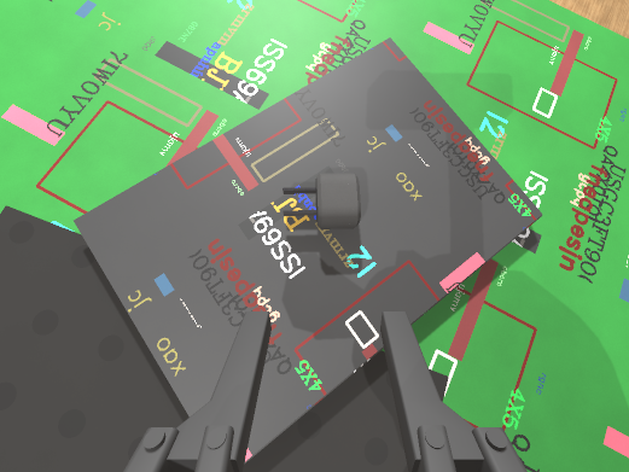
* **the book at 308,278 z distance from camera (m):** 0.167
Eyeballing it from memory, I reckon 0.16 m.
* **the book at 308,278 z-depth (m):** 0.167
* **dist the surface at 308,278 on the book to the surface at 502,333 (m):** 0.122
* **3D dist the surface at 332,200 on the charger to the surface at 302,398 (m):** 0.102
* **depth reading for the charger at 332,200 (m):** 0.151
